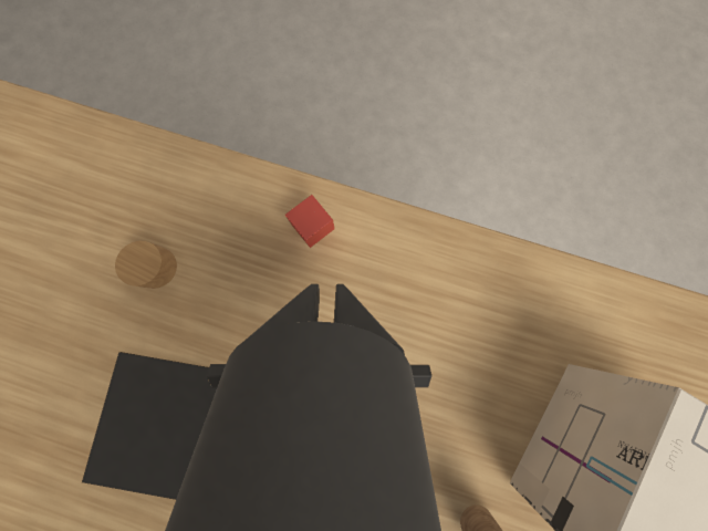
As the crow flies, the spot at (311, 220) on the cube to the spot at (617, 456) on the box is 22.3 centimetres.
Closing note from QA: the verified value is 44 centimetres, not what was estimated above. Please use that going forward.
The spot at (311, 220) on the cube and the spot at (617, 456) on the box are 44 centimetres apart.
